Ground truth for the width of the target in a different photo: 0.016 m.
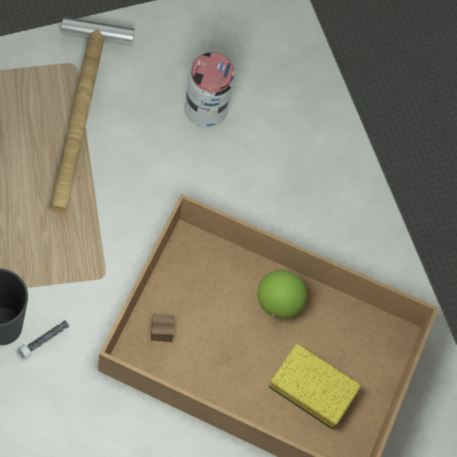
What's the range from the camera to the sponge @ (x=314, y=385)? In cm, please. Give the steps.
True size ≈ 7.1 cm
Endpoints: (300, 408), (329, 364)
Size in pixels = √((329 − 300)² + (408 − 364)²) = 53 px
Focal length ≈ 1250 px
Depth = focal length × true size / size in pixels = 1250 × 7.1 / 53 = 167.5 cm
